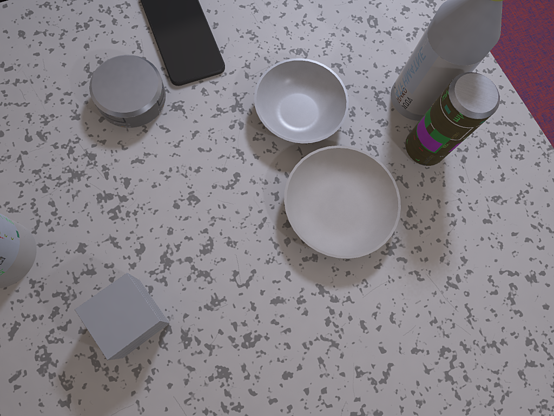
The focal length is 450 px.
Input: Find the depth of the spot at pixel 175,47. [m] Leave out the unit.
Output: 0.58
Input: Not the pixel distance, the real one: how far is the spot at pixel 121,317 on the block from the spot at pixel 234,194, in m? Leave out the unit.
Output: 0.19
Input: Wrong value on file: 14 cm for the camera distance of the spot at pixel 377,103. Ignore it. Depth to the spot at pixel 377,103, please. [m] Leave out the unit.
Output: 0.589
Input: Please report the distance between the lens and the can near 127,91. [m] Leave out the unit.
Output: 0.528
